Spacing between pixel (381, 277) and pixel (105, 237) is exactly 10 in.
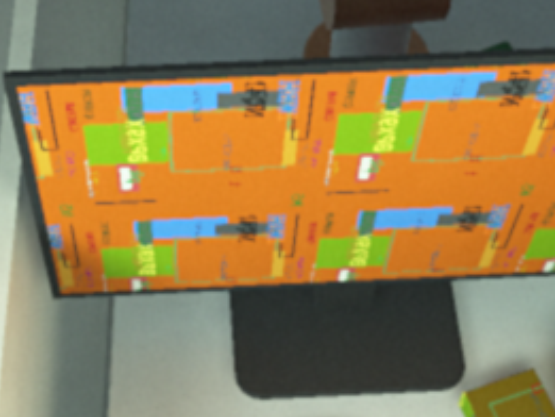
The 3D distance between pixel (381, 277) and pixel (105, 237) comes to 10 in.
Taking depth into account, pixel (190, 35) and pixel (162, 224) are 15.5 in apart.
